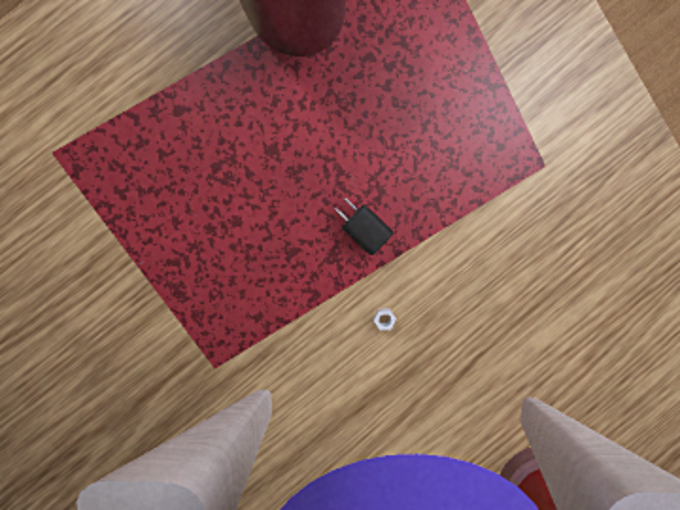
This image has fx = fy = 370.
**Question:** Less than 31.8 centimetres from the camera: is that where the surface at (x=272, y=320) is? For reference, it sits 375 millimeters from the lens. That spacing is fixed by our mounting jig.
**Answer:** No.

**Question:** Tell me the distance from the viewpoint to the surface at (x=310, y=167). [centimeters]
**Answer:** The depth is 35.7 centimetres.

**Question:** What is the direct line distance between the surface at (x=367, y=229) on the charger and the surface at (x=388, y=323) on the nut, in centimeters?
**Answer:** I get 10 centimetres.

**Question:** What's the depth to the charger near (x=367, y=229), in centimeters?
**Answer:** 34 centimetres from the camera.

